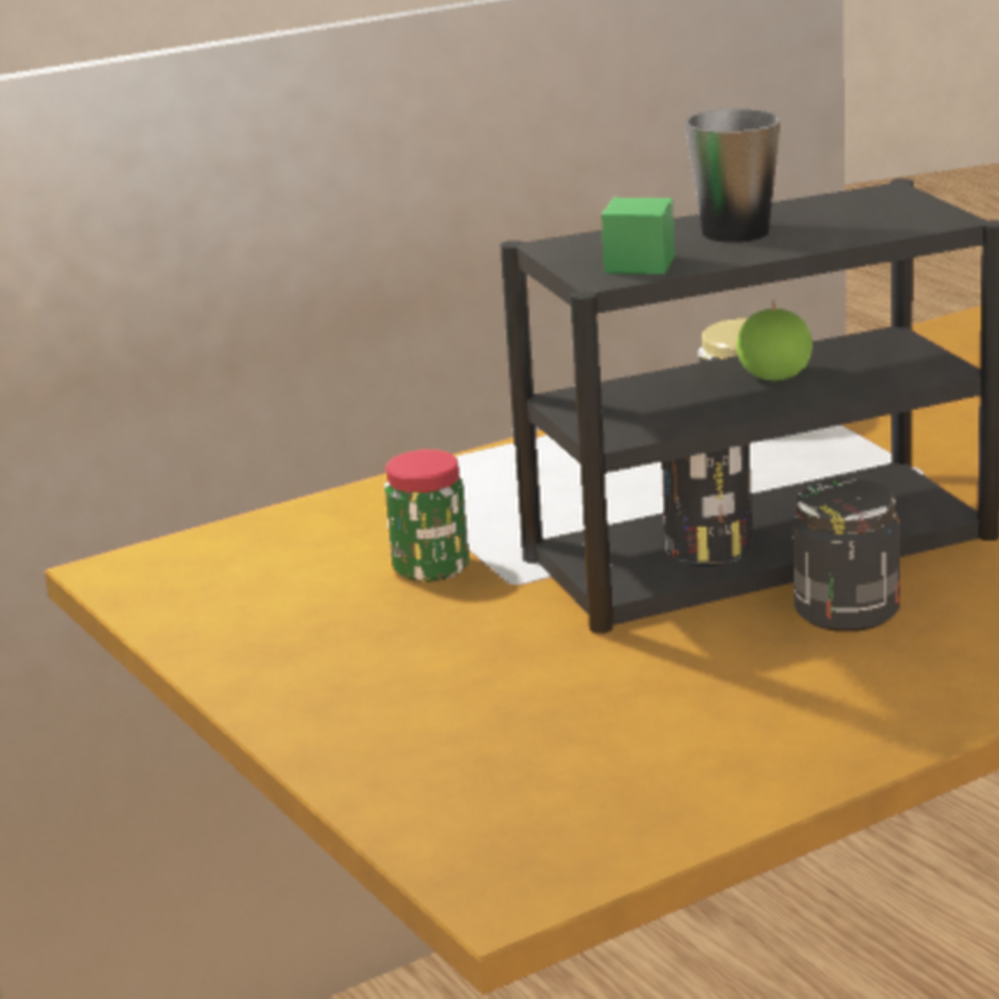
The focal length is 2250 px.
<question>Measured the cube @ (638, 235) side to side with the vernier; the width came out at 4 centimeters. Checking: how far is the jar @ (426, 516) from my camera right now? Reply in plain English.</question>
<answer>The jar @ (426, 516) sits 141 centimeters from the camera.</answer>
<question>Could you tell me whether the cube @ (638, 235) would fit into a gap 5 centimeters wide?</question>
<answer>yes</answer>
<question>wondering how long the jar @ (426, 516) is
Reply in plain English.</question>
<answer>Along its longest axis, the jar @ (426, 516) measures 8 centimeters.</answer>
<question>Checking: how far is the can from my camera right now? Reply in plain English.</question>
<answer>The can sits 139 centimeters from the camera.</answer>
